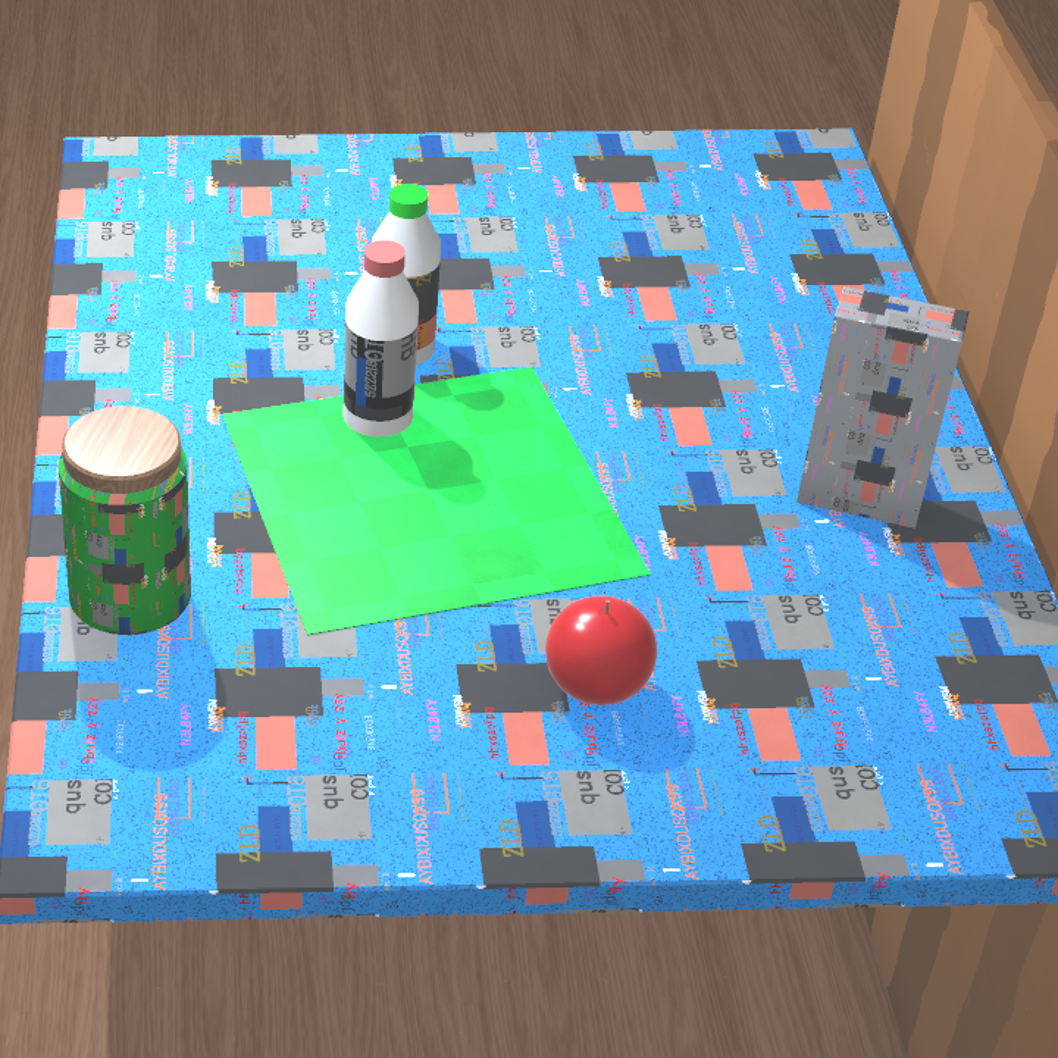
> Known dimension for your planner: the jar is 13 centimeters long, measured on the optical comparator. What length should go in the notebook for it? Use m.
0.13 m.
